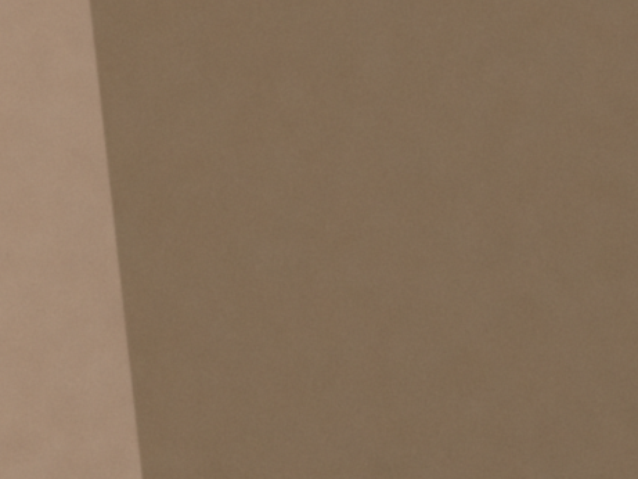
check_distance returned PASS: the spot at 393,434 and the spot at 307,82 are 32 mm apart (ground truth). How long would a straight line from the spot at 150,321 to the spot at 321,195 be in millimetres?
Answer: Straight line: 15 mm.
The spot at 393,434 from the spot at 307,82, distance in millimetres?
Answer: I get 32 mm.
